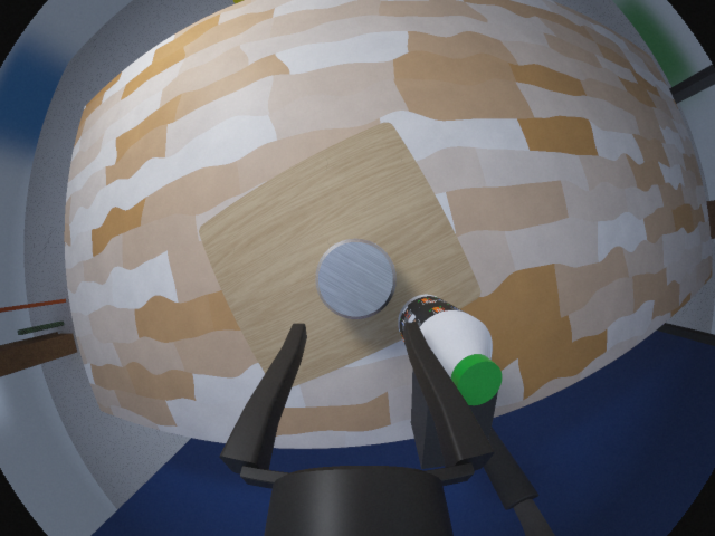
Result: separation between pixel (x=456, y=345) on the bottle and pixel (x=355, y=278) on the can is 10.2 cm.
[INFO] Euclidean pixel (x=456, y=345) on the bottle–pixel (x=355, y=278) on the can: 10.2 cm
